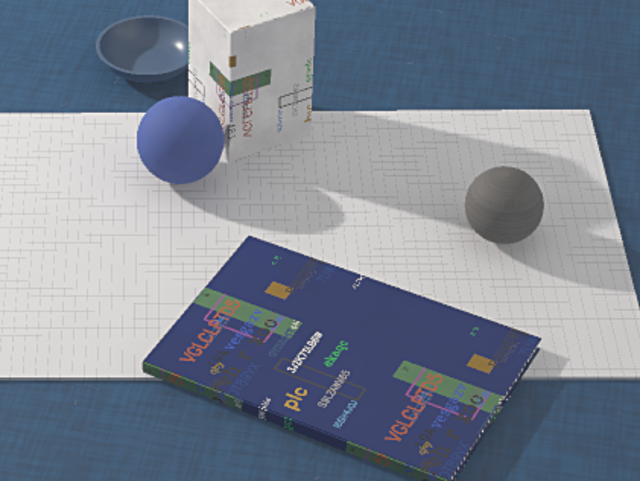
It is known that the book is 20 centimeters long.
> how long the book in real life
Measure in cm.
20 centimeters
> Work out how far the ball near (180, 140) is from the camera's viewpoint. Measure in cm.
147 centimeters
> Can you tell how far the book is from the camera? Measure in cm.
135 centimeters
